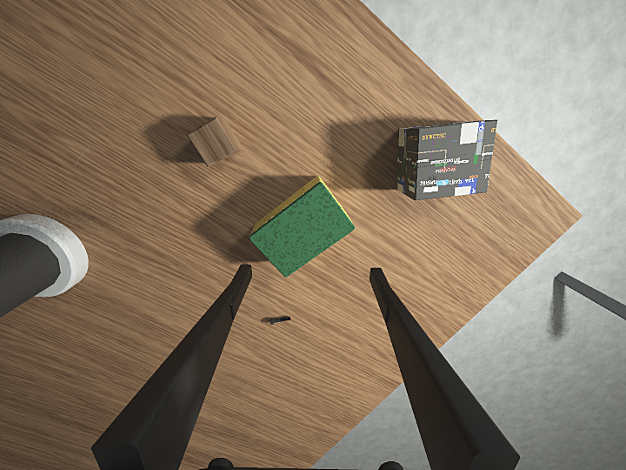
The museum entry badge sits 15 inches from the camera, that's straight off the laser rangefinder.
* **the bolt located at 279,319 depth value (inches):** 13
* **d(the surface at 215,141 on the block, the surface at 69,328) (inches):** 12.1
